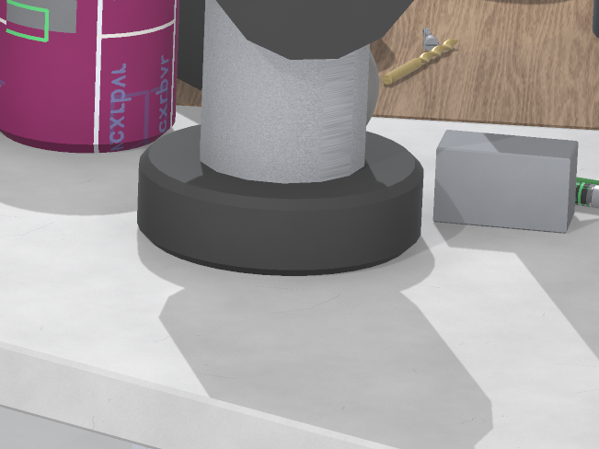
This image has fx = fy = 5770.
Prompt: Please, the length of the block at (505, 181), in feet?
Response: 0.2

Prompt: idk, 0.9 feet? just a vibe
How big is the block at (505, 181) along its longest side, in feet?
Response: 0.2

